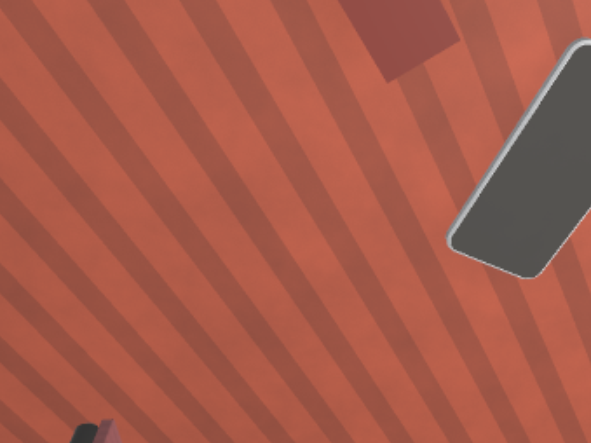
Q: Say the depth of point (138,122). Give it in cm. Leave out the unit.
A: 40
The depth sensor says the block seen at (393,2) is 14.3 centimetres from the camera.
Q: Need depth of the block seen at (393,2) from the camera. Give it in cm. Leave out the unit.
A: 14.3
